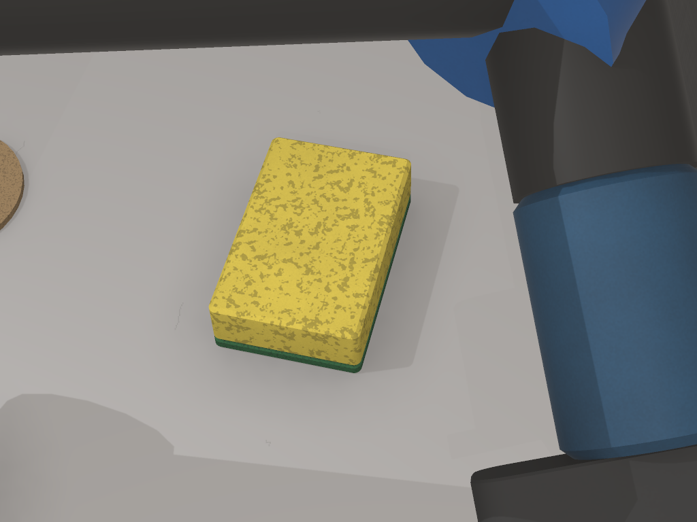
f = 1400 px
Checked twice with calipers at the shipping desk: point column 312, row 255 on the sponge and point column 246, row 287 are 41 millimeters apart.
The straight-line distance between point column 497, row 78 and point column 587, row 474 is 124 millimeters.
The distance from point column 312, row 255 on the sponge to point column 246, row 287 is 41 millimeters.
